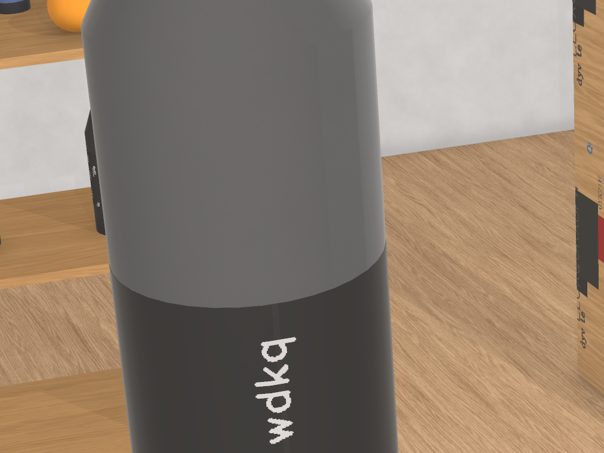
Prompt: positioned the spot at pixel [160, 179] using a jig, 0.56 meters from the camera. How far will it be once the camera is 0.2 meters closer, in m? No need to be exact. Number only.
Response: 0.36

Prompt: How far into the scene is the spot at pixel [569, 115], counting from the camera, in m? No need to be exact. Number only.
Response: 3.62

